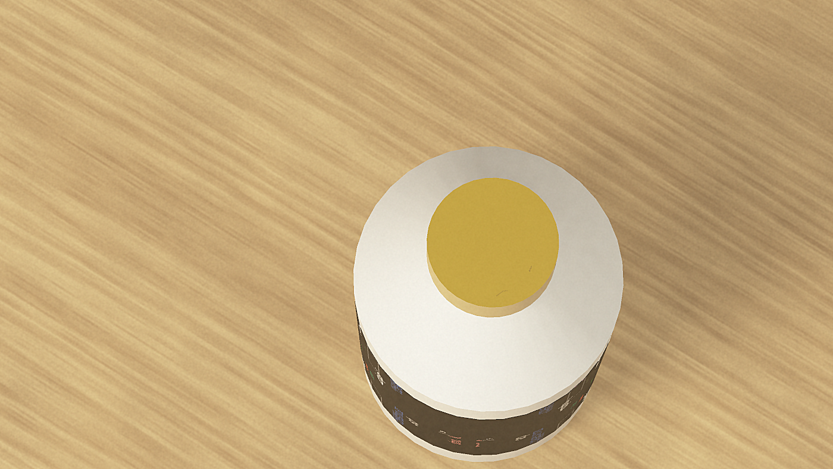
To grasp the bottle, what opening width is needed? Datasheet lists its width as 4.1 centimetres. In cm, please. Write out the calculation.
Physical size = 4.1 cm, as given
So the width is 4.1 cm.
